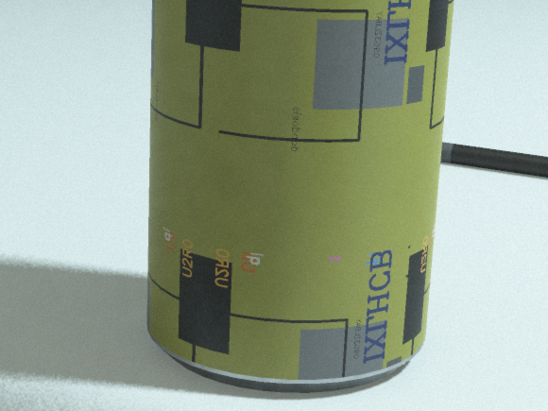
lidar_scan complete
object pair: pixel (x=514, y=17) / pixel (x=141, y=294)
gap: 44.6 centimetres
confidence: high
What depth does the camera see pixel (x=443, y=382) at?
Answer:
22.9 centimetres
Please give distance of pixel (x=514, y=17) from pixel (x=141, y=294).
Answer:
44.6 centimetres
